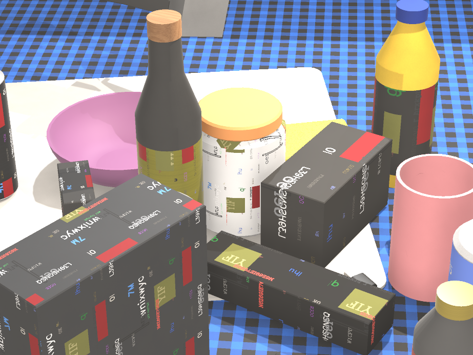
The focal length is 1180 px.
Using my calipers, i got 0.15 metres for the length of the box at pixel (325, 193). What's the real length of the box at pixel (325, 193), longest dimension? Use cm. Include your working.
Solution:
Physical size ~ 15.0 cm (given)
So the length is 15.0 cm.
